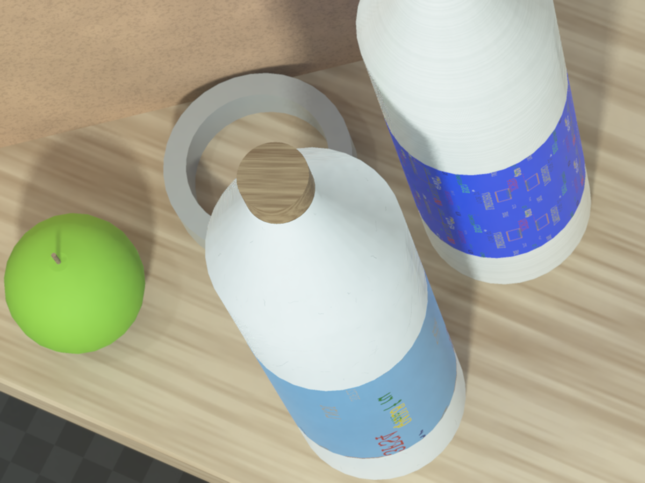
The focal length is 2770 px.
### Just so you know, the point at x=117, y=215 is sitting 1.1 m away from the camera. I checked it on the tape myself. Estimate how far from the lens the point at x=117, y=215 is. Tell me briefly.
The stated value is 1.1 m.

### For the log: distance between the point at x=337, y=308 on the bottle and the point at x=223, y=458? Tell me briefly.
Straight line: 0.196 m.

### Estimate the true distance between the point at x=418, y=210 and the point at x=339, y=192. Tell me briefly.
It comes to 0.18 m.

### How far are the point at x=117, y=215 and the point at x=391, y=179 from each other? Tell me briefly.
I get 0.11 m.

